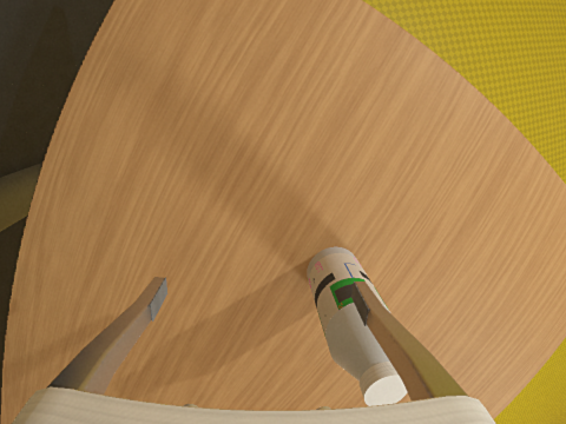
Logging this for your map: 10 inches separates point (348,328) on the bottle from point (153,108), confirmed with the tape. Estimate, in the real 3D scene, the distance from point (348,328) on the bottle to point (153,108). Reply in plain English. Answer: Taking depth into account, point (348,328) on the bottle and point (153,108) are 10 inches apart.
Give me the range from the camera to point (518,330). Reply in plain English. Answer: Seen from the camera, point (518,330) lies at a depth of 17 inches.
